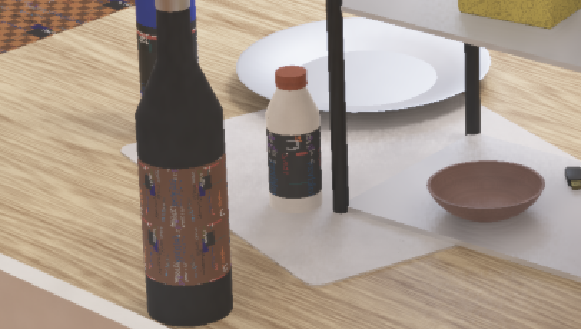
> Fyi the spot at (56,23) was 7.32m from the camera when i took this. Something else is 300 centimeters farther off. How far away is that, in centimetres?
1032
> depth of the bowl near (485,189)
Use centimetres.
373
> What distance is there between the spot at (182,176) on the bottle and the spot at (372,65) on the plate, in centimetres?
83
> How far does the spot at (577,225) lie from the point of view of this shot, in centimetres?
364
